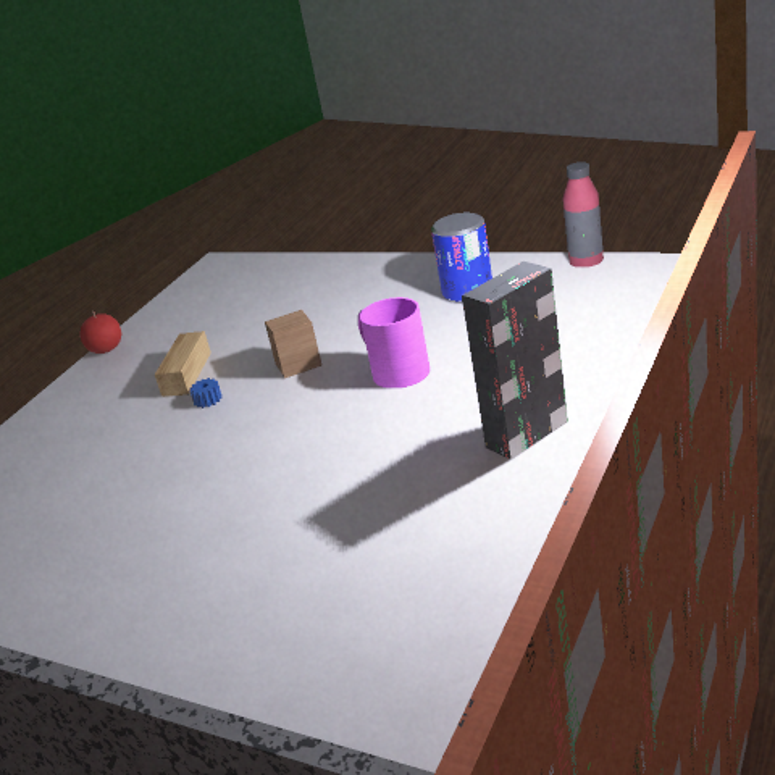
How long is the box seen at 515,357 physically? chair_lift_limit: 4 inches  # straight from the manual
~7.9 inches.
